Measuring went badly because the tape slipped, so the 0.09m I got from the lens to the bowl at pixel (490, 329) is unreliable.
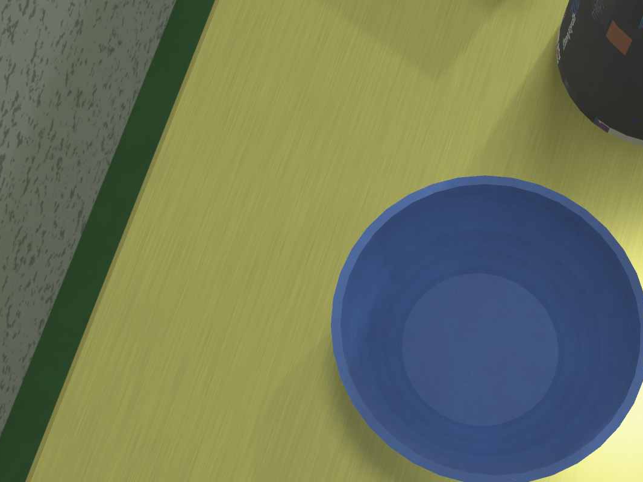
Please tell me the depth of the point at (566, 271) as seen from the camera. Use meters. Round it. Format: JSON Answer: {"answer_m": 0.49}
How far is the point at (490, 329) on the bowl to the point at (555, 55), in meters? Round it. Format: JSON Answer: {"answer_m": 0.11}
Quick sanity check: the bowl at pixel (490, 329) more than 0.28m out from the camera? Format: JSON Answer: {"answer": true}
